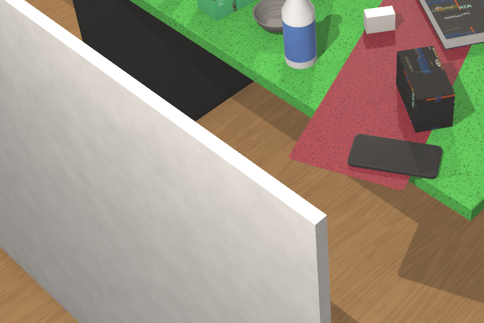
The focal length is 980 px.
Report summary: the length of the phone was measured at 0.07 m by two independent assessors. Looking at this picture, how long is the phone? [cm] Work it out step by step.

True span = 7.0 cm (from the question)
Answer: 7.0 cm
